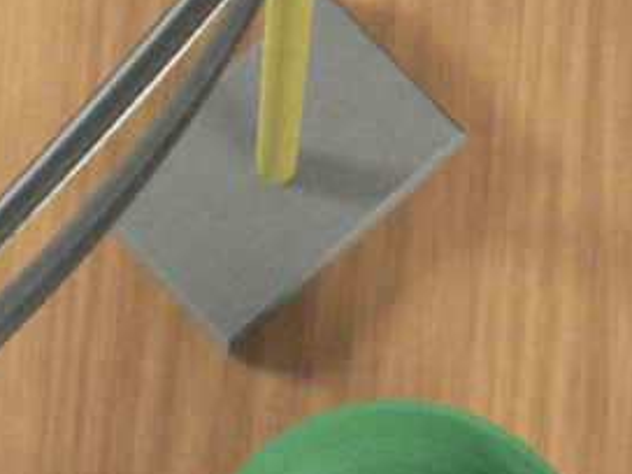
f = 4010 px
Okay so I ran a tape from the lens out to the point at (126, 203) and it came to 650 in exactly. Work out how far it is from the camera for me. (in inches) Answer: It looks closer to 41.9 in, so I'd double-check that 650 in.
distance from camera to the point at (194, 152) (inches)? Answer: approx. 47.3 in
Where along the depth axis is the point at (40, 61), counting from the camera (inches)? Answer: approx. 48.1 in
